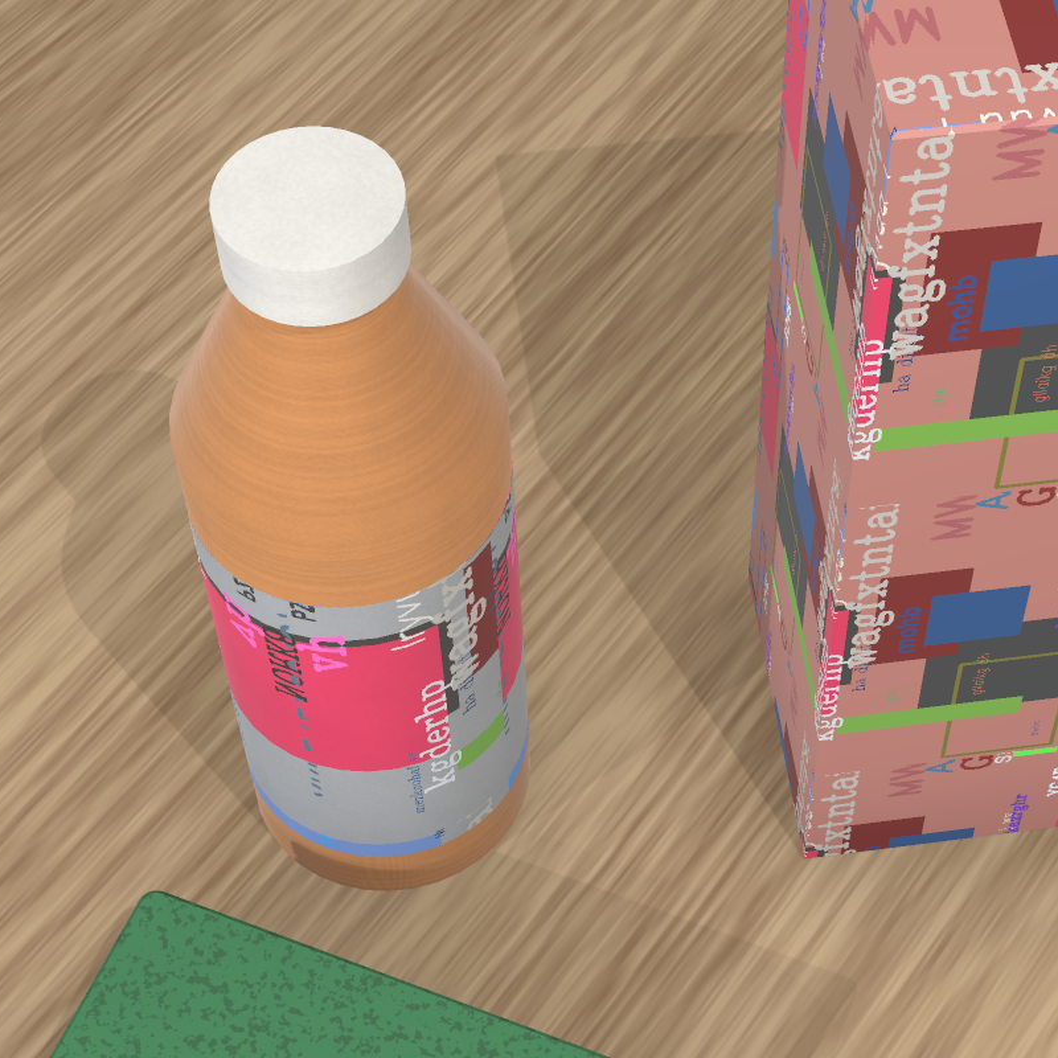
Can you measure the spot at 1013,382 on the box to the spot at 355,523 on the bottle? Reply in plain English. Straight-line distance, the spot at 1013,382 on the box to the spot at 355,523 on the bottle: 109mm.
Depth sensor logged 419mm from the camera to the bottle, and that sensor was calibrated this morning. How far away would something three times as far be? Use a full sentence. That comes to 1257mm.
